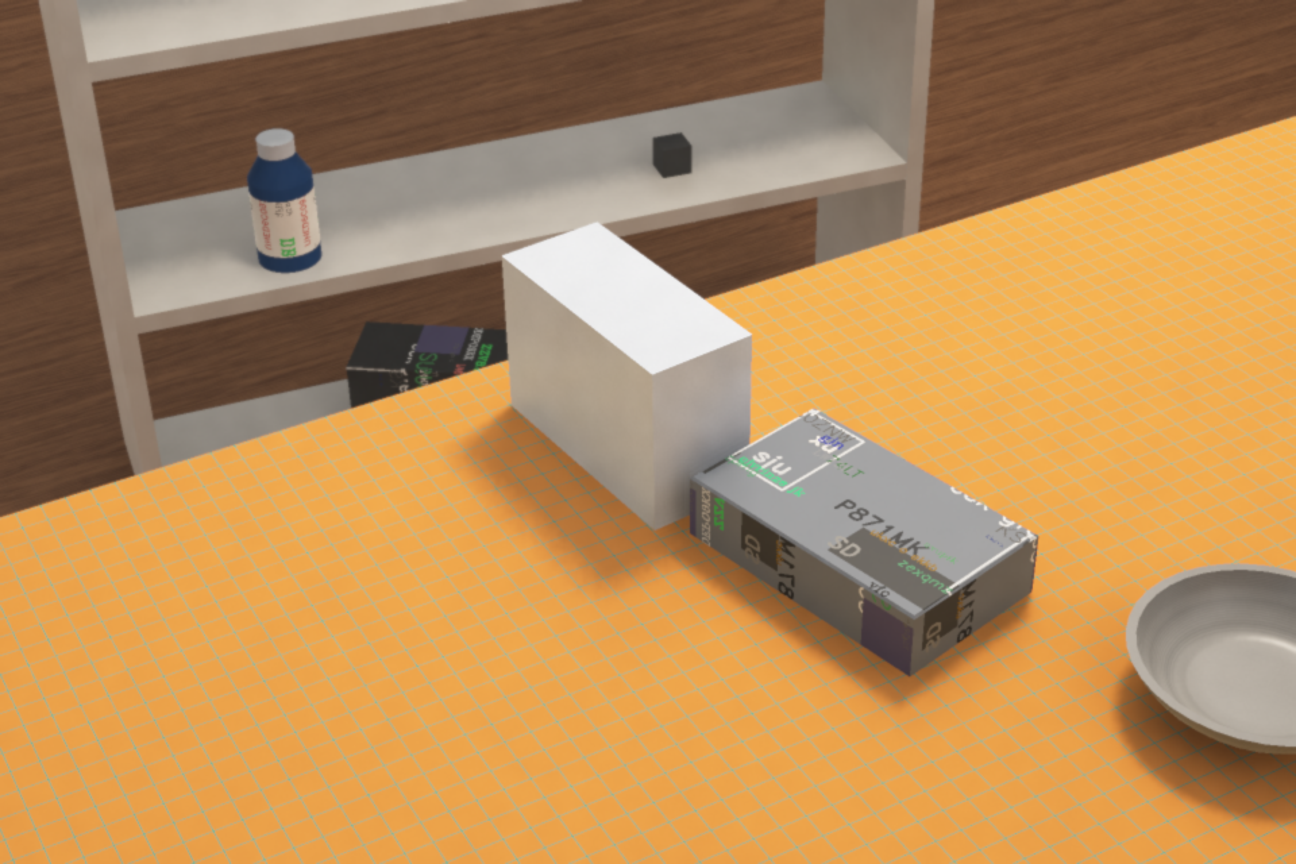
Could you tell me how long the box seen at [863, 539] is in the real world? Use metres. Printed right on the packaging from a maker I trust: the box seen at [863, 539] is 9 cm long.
0.09

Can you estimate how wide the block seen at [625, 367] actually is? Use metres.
0.094

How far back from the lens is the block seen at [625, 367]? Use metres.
0.607

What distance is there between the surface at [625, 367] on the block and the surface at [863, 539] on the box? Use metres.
0.085

